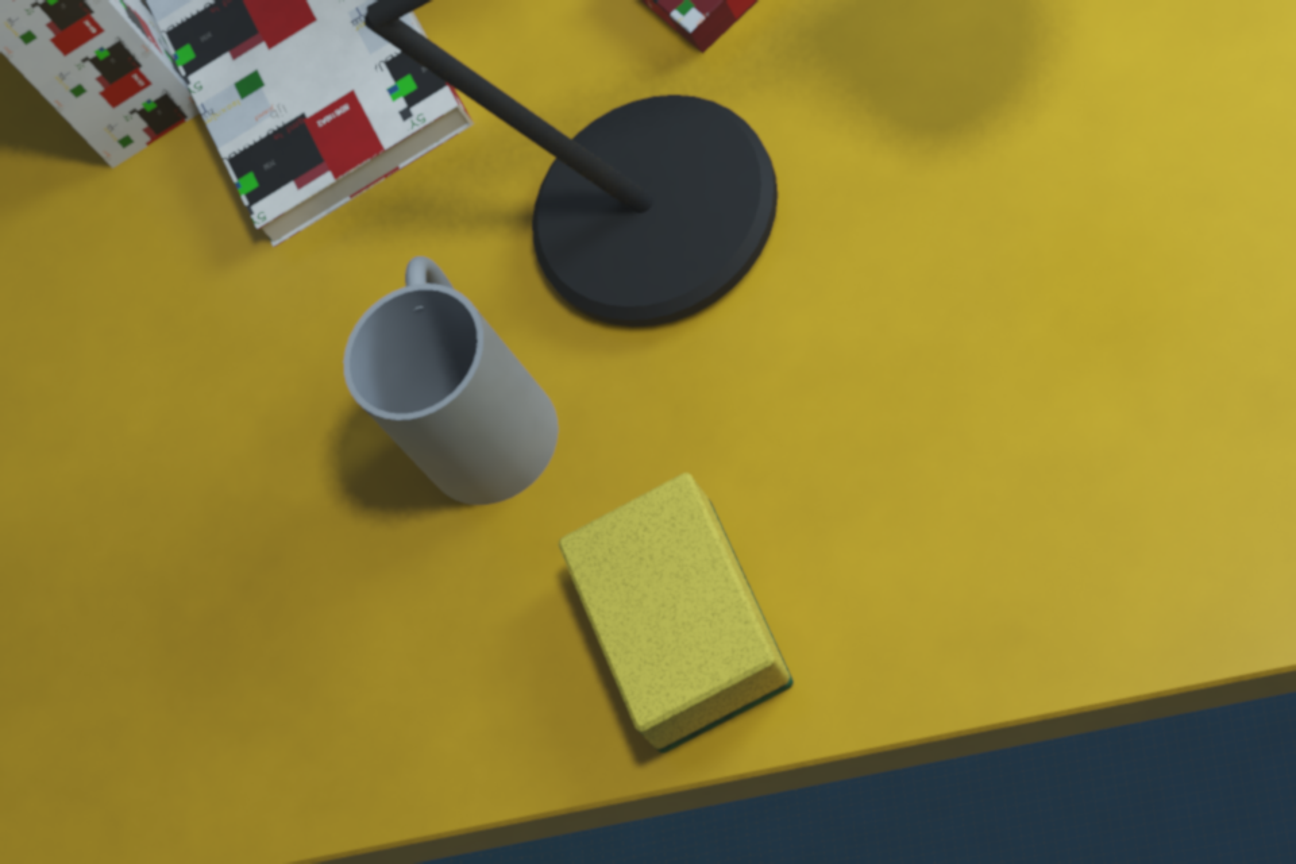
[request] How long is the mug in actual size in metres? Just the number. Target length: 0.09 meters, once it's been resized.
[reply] 0.12
